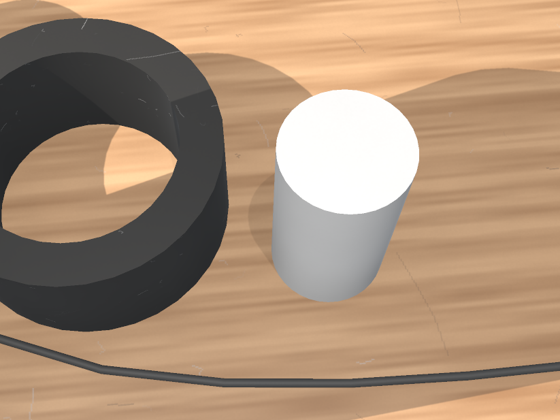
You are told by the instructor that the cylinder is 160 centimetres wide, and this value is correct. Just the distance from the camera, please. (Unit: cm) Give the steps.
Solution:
160 centimetres can't be right, so I'll go by the picture.
Actual size ~ 4.2 cm
Edge pixels: (275, 171), (398, 218)
Size in the image = sqrt((398 - 275)**2 + (218 - 171)**2) = 132 px
Focal length ~ 790 px
Distance = focal length * actual size / size in the image = 790 * 4.2 / 132 = 25.1 cm
